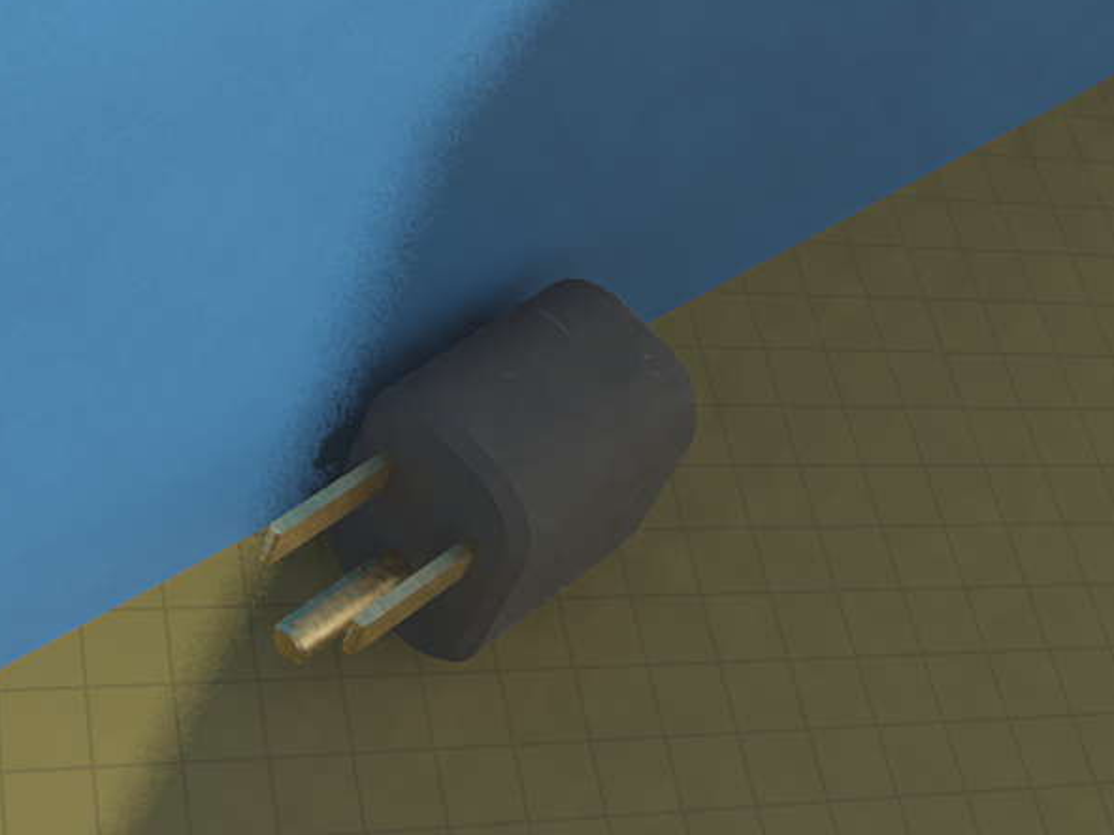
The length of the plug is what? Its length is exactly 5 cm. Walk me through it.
True size ≈ 5.0 cm, as given
No estimate is needed, so the answer is 5.0 cm.
